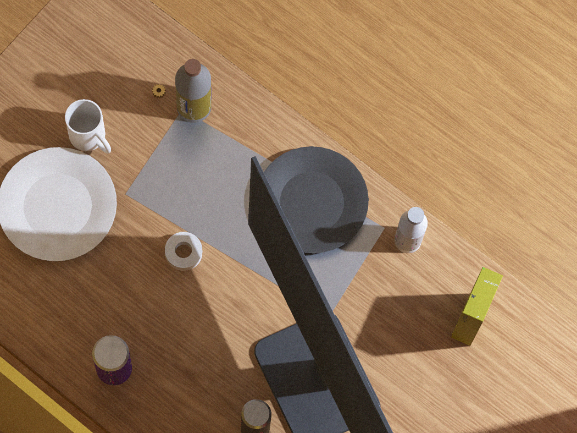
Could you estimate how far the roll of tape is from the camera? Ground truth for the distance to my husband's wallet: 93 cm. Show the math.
Physical size ≈ 6.9 cm
Endpoints: (165, 251), (201, 251)
Size in the image = 201 - 165 = 36 px
Focal length ≈ 1910 px
Depth = focal length · physical size / size in the image = 1910 · 6.9 / 36 = 366.1 cm
